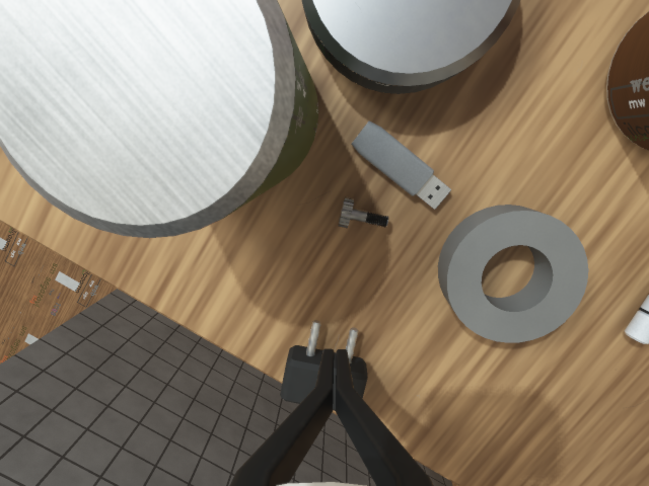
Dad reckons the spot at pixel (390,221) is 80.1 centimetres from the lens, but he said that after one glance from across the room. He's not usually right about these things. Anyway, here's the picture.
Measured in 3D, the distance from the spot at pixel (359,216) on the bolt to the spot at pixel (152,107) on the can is 11.9 centimetres.
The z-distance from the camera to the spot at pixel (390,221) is 20.9 centimetres.
